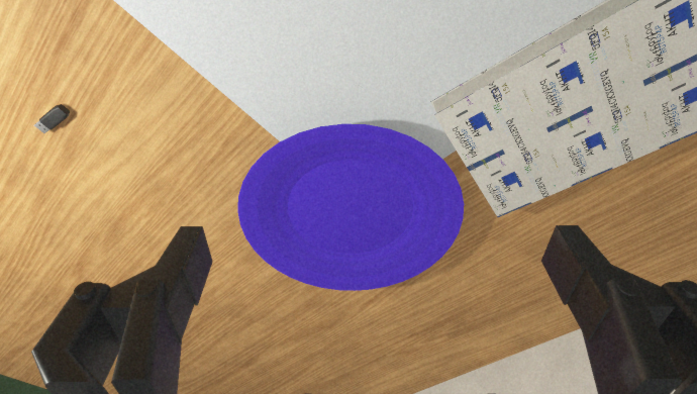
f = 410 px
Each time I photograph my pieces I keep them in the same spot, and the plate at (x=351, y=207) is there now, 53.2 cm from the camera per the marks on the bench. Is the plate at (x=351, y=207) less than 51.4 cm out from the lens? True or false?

false

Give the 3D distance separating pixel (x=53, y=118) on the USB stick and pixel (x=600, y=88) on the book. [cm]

56.4

